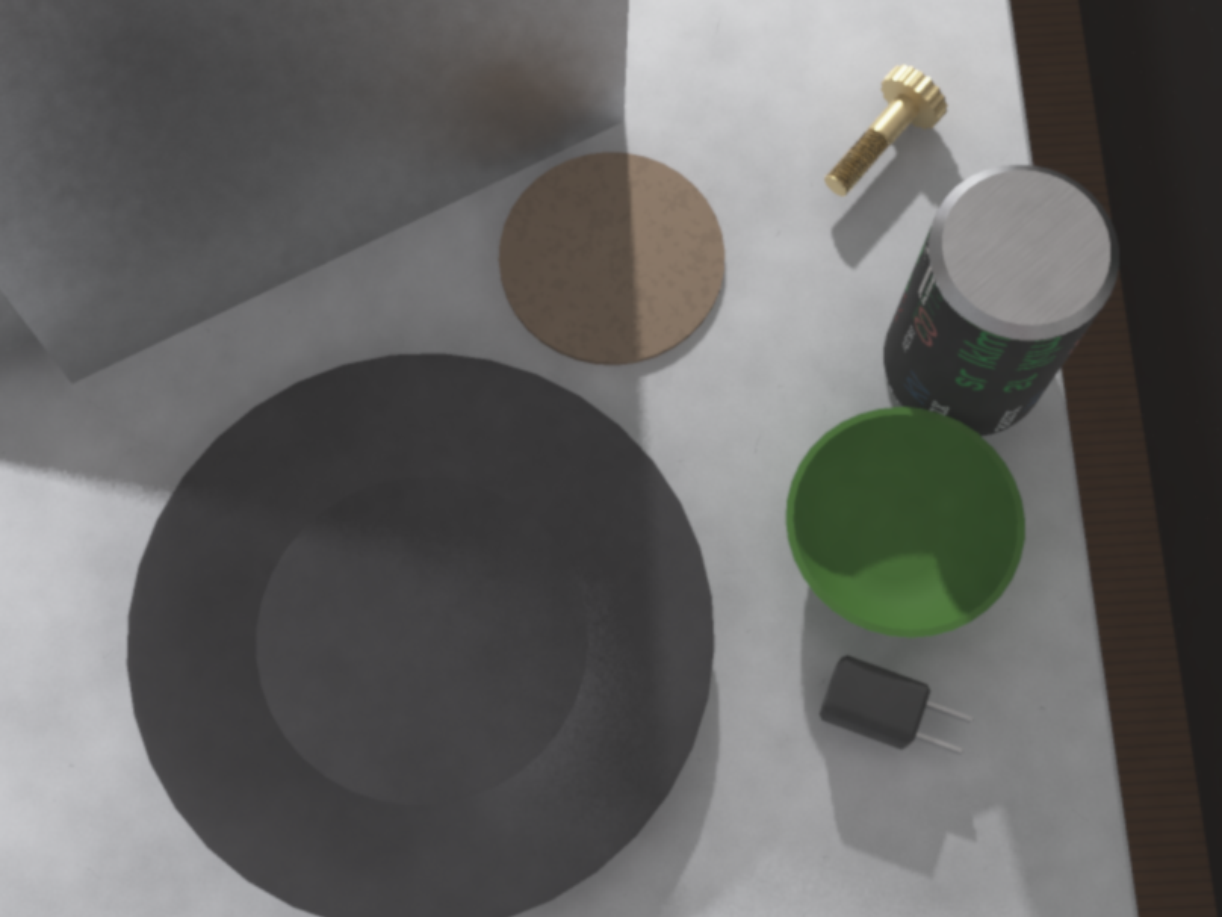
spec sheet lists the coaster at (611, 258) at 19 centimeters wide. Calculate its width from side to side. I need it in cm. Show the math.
Actual size = 19.0 cm (given)
Answer: 19.0 cm
